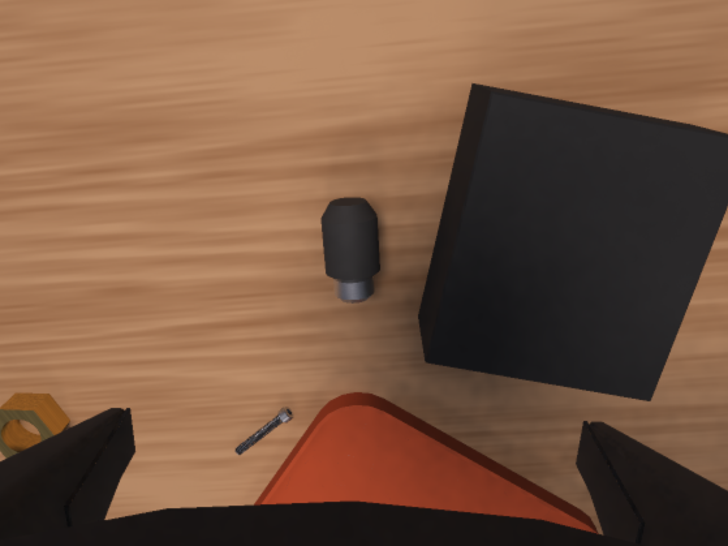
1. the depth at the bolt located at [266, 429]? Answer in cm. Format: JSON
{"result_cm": 33.7}
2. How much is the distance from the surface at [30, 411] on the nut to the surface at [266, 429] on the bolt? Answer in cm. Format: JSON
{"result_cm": 12.1}
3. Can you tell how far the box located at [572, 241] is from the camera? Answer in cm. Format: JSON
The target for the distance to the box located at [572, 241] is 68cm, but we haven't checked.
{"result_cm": 25.3}
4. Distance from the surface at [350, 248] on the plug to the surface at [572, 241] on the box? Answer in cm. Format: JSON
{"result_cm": 9.3}
